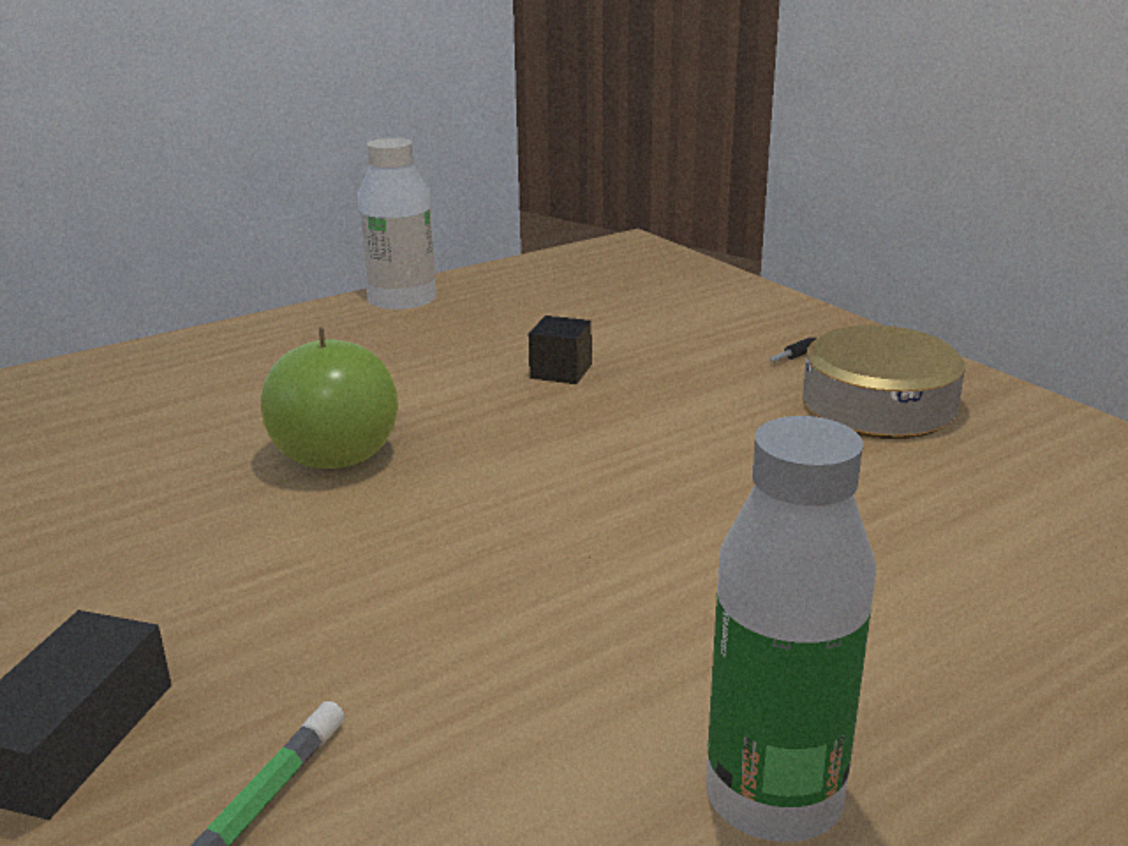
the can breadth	3.2 inches
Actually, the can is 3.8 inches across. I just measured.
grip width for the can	3.8 inches
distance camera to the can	27.2 inches
